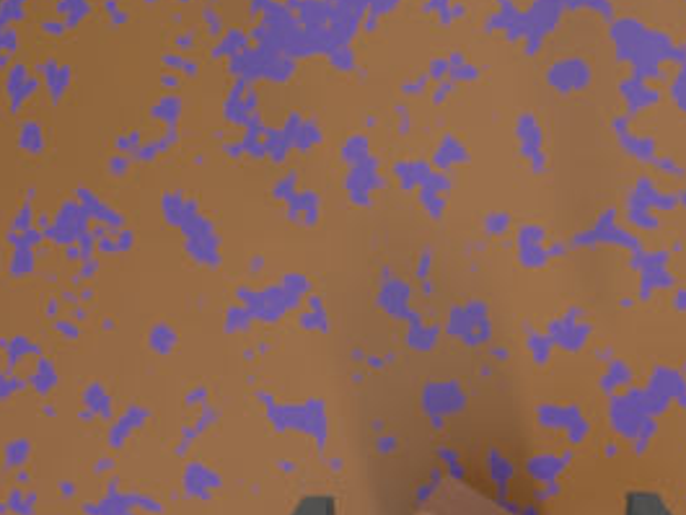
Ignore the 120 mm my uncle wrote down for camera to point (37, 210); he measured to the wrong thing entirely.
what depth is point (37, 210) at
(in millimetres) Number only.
226

